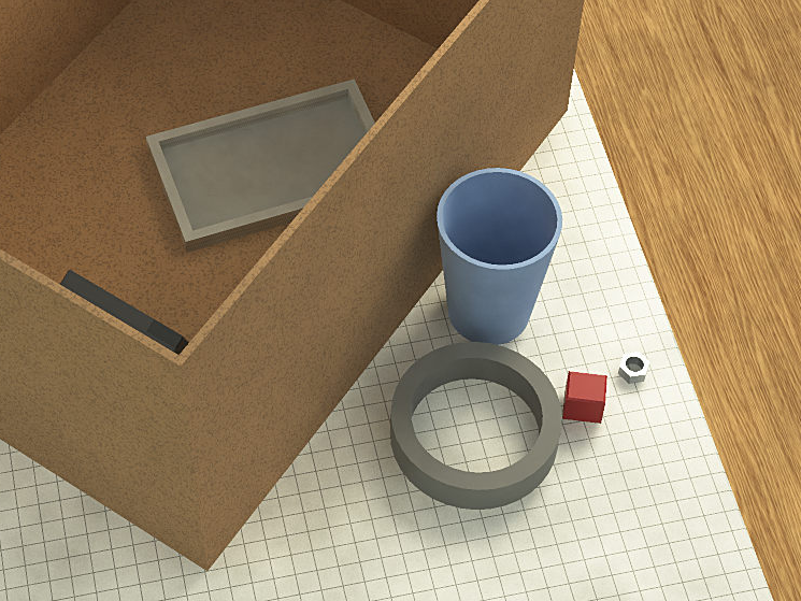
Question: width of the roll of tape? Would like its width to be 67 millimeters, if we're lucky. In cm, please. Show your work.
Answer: Distance ≈ 110.9 cm
Endpoints: (390, 425), (560, 425)
Size in pixels = 560 − 390 = 170 px
Focal length ≈ 1940 px
Real size = distance × size in pixels / focal length = 110.9 × 170 / 1940 = 9.7 cm
